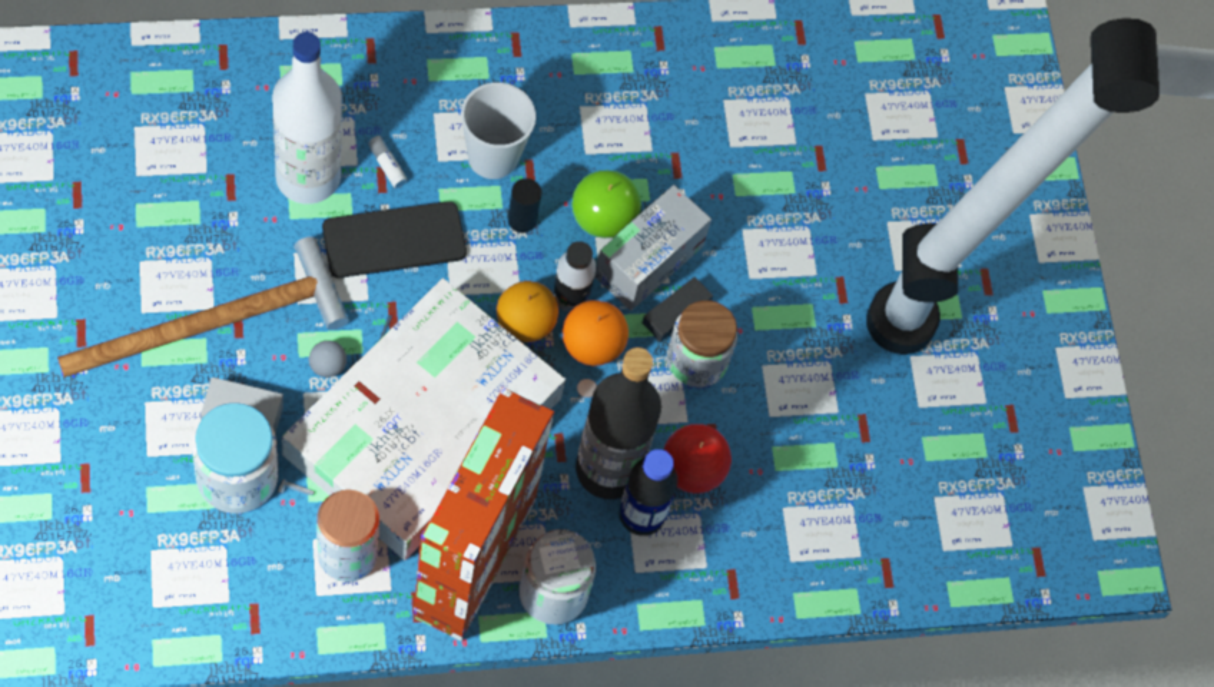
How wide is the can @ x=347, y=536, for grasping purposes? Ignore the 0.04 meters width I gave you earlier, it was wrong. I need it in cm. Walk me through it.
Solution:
Depth ≈ 269.3 cm
Edges: (317, 536), (377, 536)
Size in pixels = 377 − 317 = 60 px
Focal length ≈ 2540 px
Actual size = depth × size in pixels / focal length = 269.3 × 60 / 2540 = 6.4 cm
